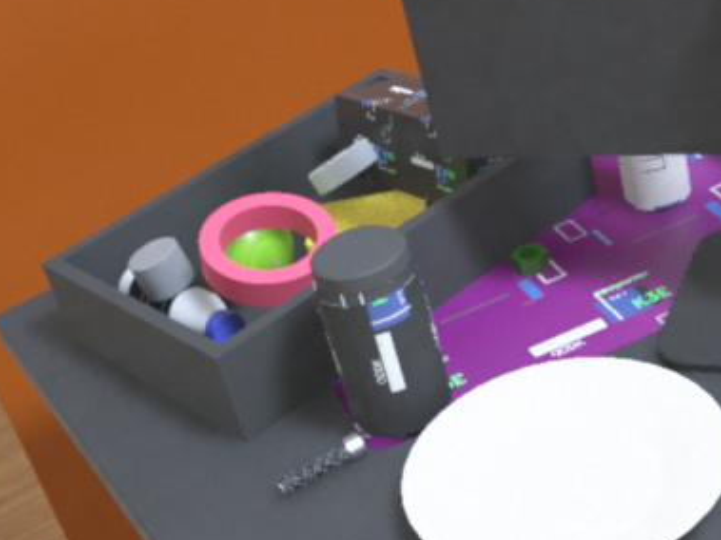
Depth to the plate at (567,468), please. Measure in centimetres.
The range from the camera to the plate at (567,468) is 86.8 centimetres.
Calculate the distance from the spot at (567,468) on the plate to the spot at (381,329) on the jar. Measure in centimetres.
The vector from the spot at (567,468) on the plate to the spot at (381,329) on the jar has a length of 14.8 centimetres.
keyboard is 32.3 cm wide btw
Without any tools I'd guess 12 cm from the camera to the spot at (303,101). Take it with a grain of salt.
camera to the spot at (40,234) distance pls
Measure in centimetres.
The camera is separated from the spot at (40,234) by 144.2 centimetres.
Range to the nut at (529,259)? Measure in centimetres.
The camera depth at the nut at (529,259) is 107 centimetres.
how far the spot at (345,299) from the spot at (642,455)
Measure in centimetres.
The Euclidean distance from the spot at (345,299) to the spot at (642,455) measures 21.2 centimetres.
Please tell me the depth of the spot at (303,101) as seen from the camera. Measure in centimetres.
The distance between the lens and the spot at (303,101) is 153.8 centimetres.
